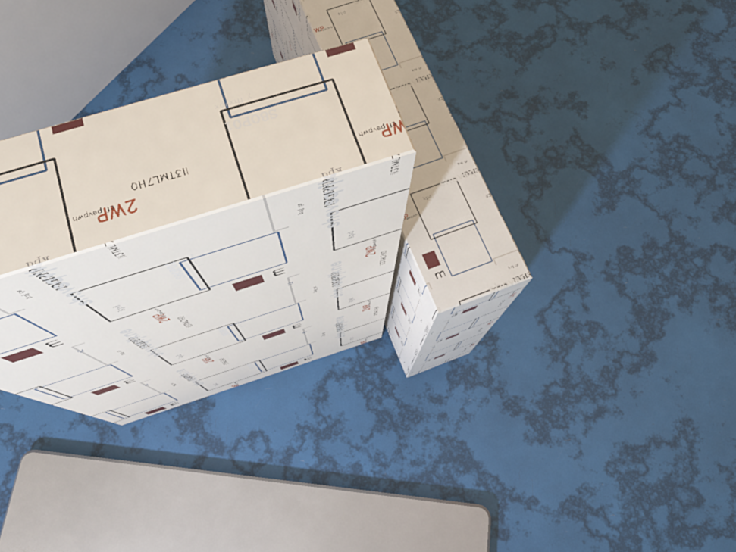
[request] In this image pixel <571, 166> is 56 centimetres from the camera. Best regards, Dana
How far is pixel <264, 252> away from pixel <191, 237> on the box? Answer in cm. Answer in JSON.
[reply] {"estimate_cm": 4.2}
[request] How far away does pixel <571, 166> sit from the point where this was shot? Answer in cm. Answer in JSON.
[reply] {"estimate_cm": 56}
